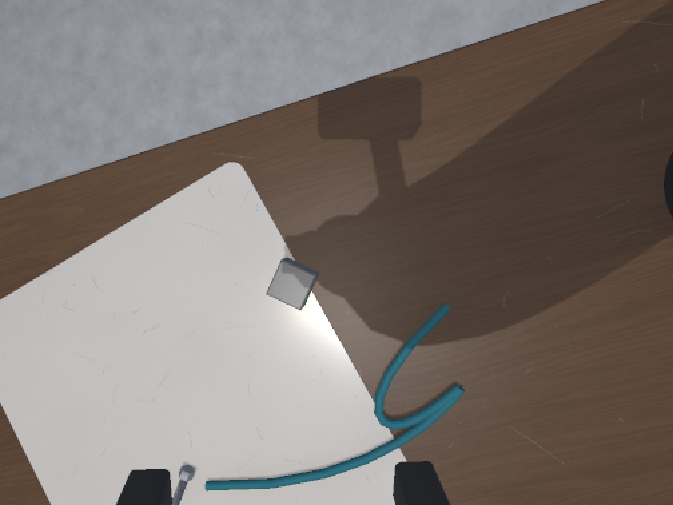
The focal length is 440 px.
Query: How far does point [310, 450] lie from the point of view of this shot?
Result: 307 millimeters.
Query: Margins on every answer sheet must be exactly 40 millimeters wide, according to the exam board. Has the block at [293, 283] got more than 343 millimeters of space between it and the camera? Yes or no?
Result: No.
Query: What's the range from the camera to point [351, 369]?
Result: 304 millimeters.
